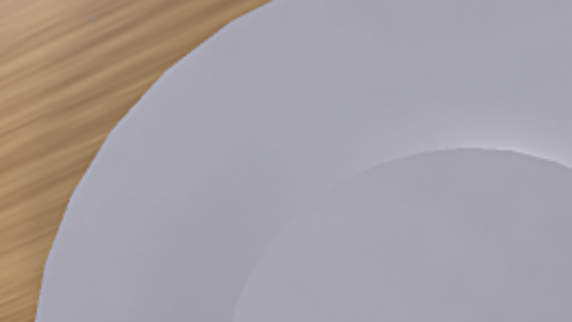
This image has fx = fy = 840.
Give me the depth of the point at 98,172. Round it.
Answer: About 18cm.
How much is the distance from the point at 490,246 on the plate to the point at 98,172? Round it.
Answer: About 9cm.
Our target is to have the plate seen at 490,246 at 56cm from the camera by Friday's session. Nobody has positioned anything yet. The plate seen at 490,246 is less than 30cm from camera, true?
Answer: Yes.
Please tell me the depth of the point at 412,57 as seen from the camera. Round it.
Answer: About 17cm.
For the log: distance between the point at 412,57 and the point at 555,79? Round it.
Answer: About 3cm.
